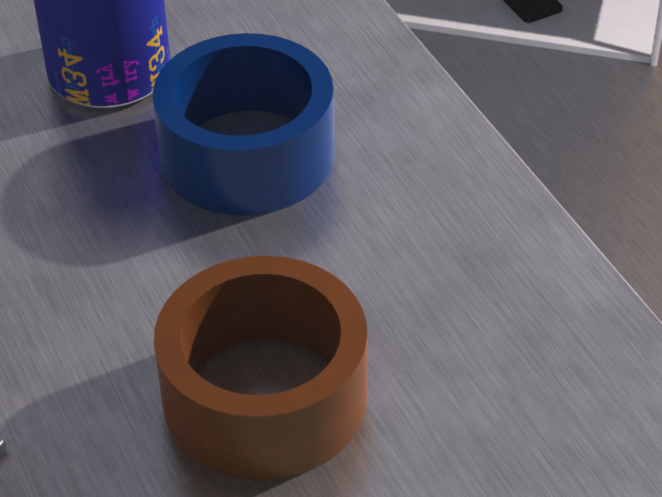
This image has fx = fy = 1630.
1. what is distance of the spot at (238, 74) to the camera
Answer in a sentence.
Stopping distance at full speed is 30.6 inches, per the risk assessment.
In camera coordinates, the spot at (238, 74) has a depth of 36.8 inches.
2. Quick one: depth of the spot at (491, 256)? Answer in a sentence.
The distance from the camera to the spot at (491, 256) is 34.2 inches.
